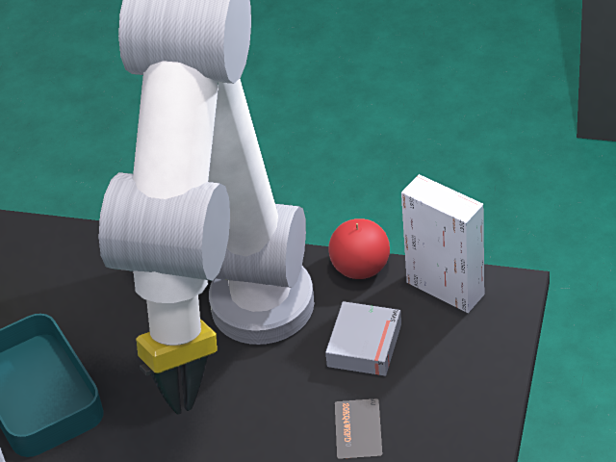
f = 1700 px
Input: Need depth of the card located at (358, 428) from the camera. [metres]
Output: Around 2.05m
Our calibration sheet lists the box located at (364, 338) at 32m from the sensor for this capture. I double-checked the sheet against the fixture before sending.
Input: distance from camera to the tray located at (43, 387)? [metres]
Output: Around 2.13m
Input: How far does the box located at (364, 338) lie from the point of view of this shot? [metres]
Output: That 32m doesn't fit this picture. I'd estimate 2.11m.
